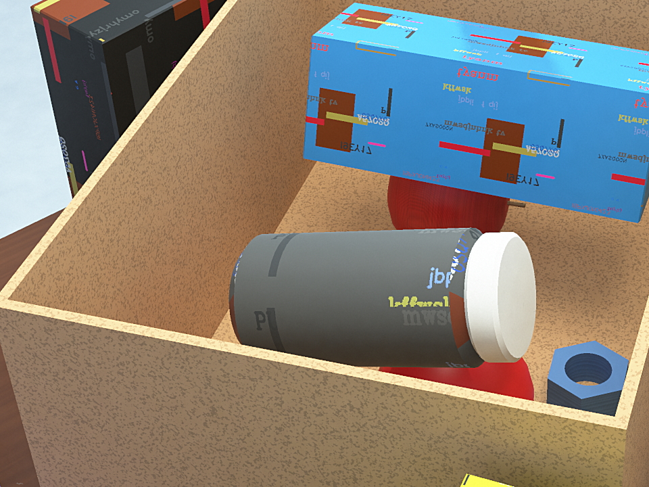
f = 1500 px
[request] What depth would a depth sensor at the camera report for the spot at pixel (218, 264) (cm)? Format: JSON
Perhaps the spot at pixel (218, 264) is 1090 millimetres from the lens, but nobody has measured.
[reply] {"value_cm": 83}
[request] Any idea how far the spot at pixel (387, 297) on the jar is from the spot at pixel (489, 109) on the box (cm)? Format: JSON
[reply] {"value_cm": 15}
